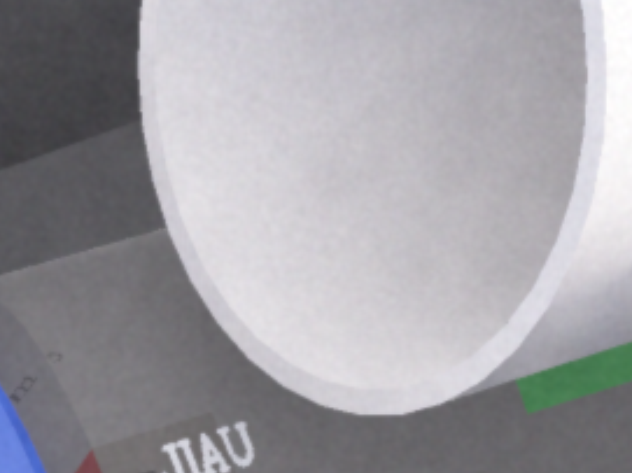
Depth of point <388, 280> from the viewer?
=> 46.6 centimeters
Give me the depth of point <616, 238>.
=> 41.6 centimeters
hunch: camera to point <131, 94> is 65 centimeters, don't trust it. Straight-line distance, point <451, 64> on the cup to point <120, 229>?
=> 12.2 centimeters
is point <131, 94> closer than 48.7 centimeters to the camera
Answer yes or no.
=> no
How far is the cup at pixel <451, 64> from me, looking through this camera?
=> 48.5 centimeters
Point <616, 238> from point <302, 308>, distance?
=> 5.4 centimeters
